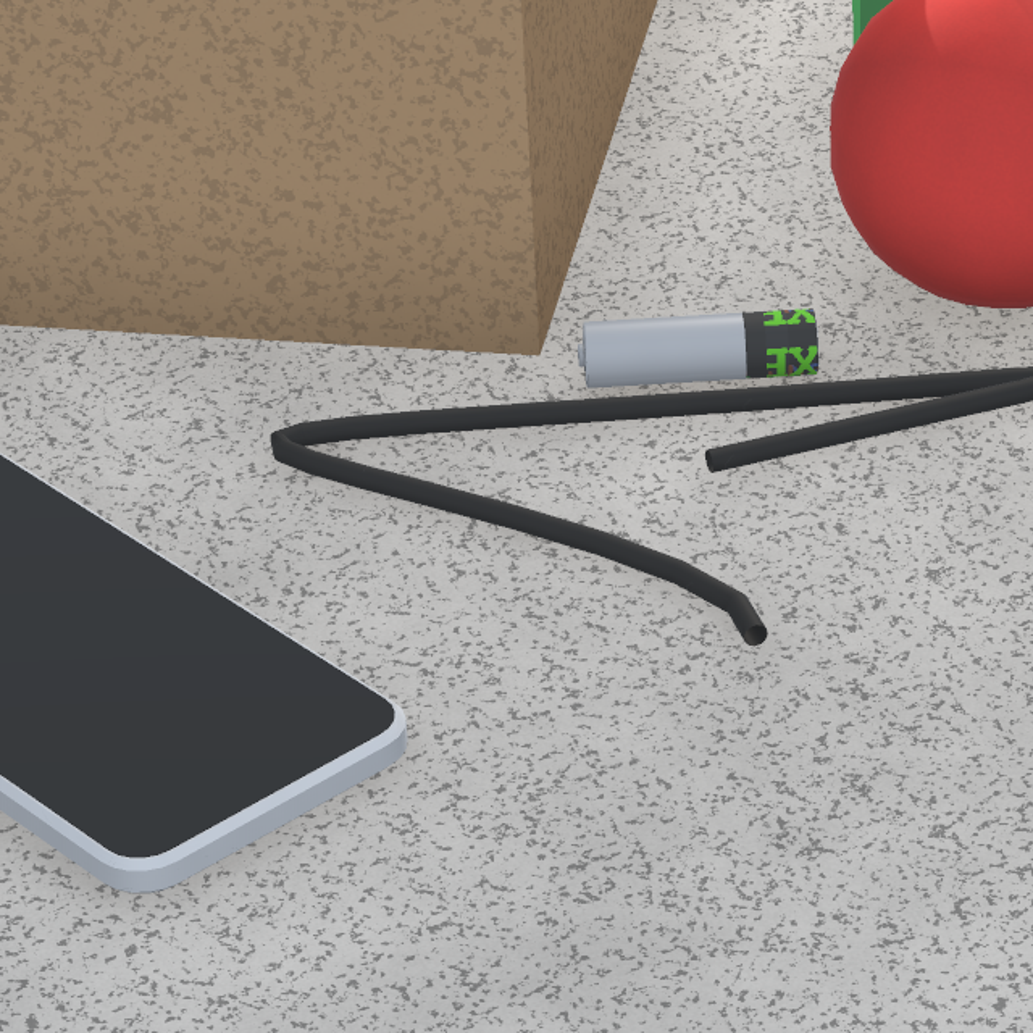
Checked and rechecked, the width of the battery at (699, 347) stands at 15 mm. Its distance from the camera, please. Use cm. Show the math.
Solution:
Physical size = 1.5 cm (from the question)
Edges: (696, 315), (699, 379)
Size in the image = √((699 - 696)² + (379 - 315)²) = 64 px
Focal length ≈ 5030 px
Distance from the camera = focal length · physical size / size in the image = 5030 · 1.5 / 64 = 117.9 cm
